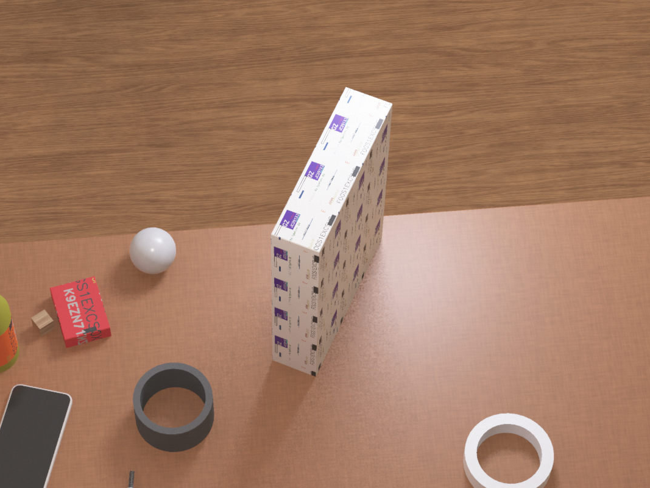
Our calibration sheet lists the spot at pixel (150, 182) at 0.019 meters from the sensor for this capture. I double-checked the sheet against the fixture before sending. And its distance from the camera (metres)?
It looks closer to 3.61 meters, so I'd double-check that 0.019 meters.
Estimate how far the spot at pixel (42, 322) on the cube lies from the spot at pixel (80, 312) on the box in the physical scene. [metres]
0.05 meters
